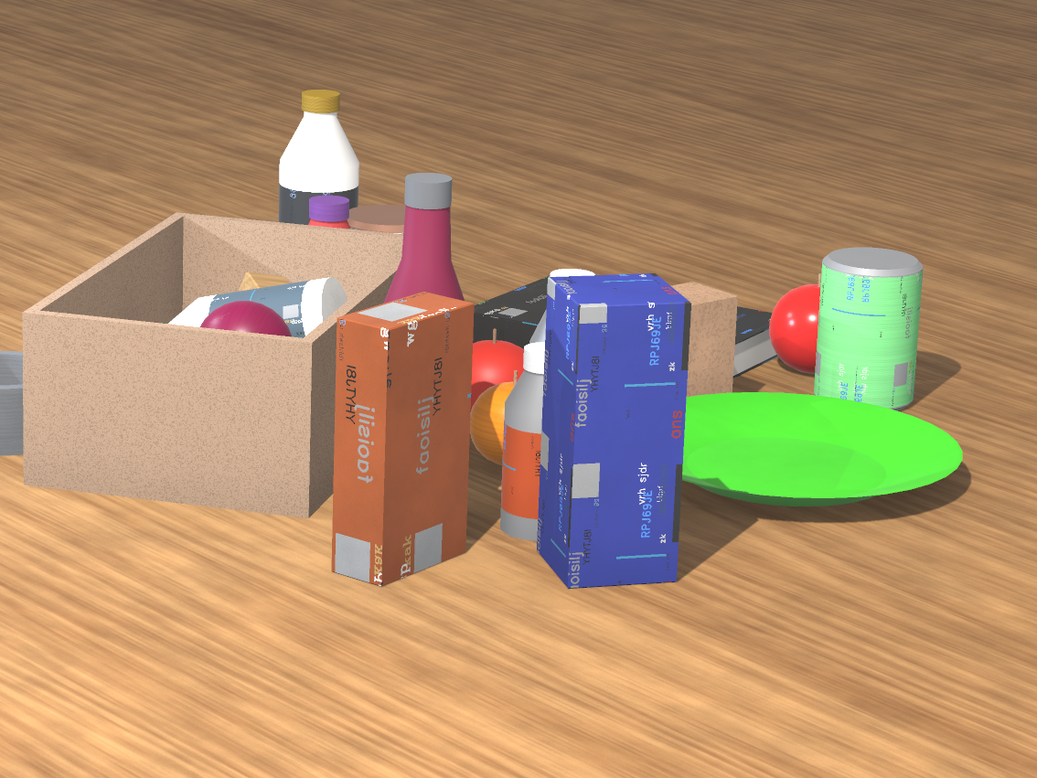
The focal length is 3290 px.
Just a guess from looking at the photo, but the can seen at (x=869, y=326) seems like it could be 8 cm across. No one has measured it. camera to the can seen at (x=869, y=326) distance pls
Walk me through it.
Physical span ≈ 7.3 cm
Opposite edges: (818, 323), (918, 331)
Apparent span = √((918 − 818)² + (331 − 323)²) = 100 px
Distance from the camera = focal length × physical span ÷ apparent span = 3290 × 7.3 ÷ 100 = 240.2 cm
